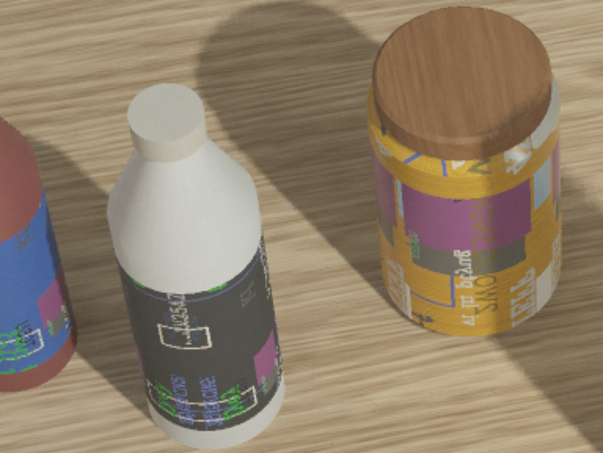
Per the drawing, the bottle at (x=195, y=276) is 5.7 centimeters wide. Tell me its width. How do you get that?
Real size ≈ 5.7 cm (from the question)
There's nothing to calculate: the width is 5.7 cm.
